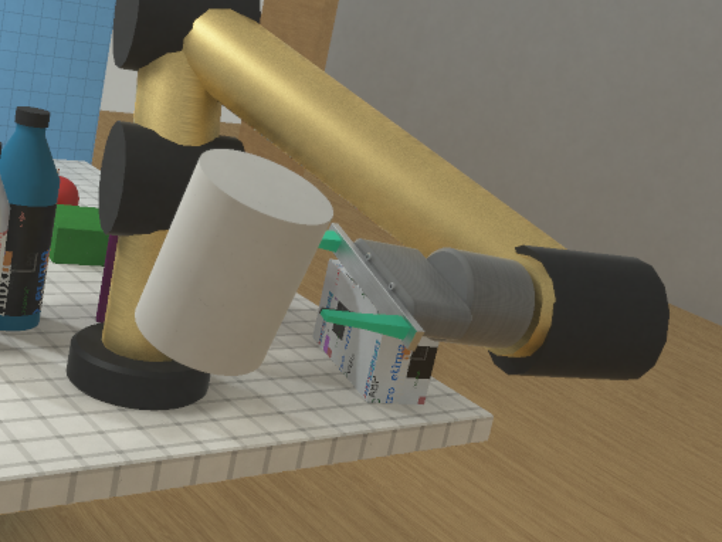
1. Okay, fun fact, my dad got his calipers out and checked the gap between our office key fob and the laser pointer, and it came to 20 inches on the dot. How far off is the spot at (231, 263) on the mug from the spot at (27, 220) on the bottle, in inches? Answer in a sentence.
Measured in 3D, the distance from the spot at (27, 220) on the bottle to the spot at (231, 263) on the mug is 18.6 inches.
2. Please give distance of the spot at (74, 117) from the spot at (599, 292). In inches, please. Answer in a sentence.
The segment joining the spot at (74, 117) and the spot at (599, 292) has a length of 46.8 inches.
